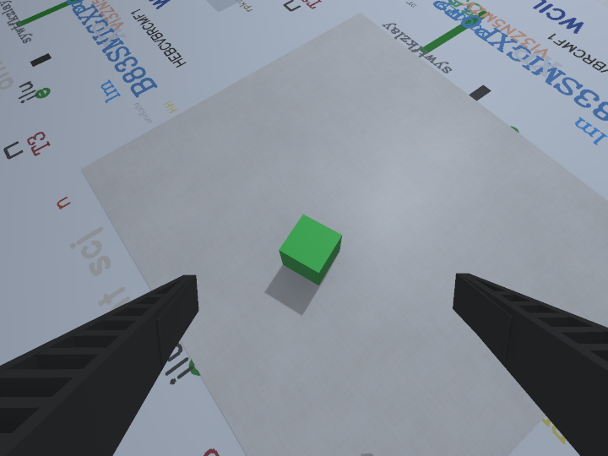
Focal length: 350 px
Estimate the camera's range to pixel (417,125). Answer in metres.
0.302m
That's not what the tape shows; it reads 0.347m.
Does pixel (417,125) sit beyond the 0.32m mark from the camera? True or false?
True
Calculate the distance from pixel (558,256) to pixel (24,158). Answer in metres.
0.499m
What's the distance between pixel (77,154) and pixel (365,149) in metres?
0.285m
